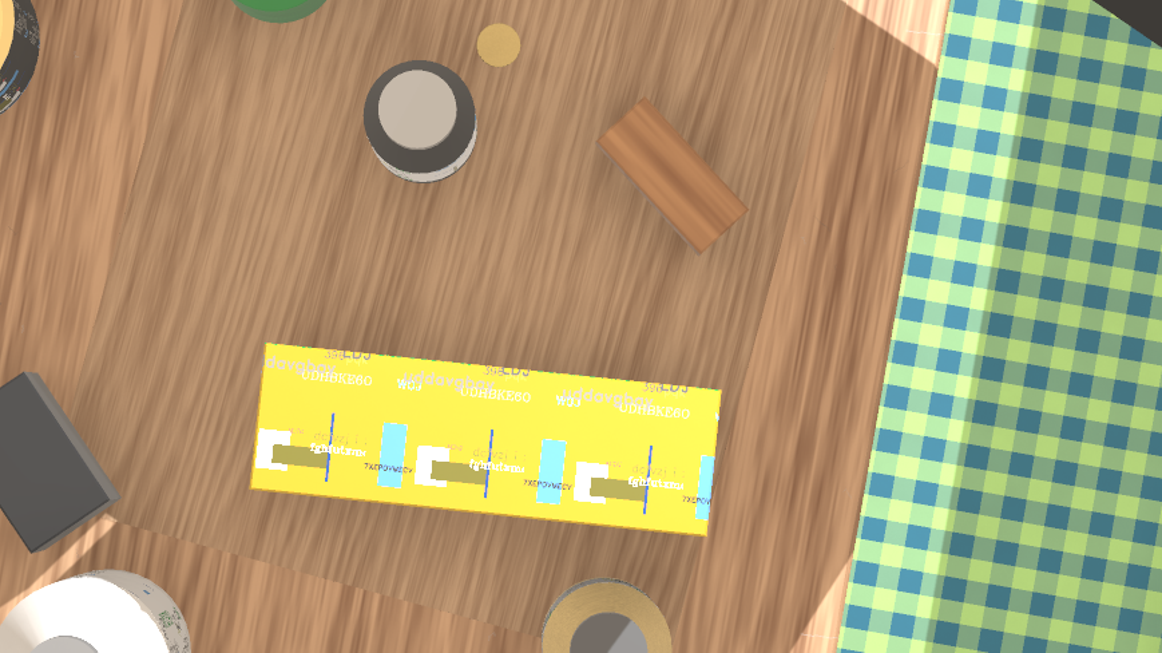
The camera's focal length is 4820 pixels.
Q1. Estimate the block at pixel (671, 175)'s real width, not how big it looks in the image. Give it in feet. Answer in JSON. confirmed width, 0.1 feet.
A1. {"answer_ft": 0.1}

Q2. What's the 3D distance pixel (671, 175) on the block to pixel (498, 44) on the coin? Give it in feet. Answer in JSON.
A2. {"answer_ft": 0.3}

